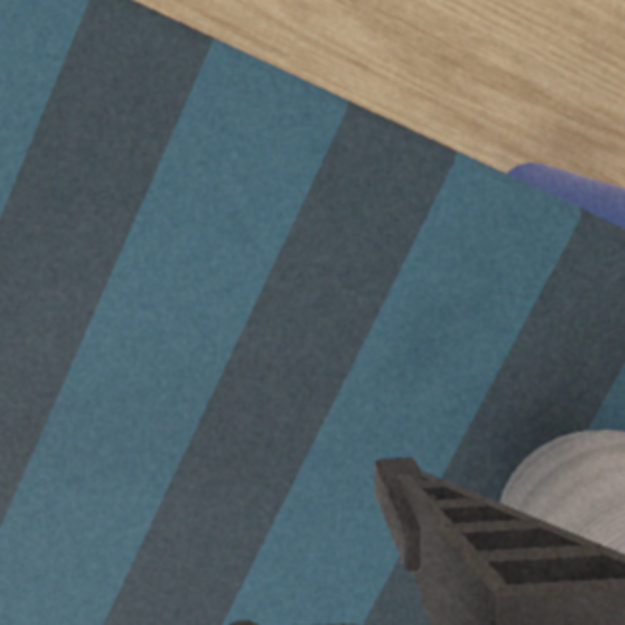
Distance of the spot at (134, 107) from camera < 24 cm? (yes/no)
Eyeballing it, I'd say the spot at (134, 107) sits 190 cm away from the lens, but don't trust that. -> Yes.
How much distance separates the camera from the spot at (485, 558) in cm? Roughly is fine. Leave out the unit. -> 11
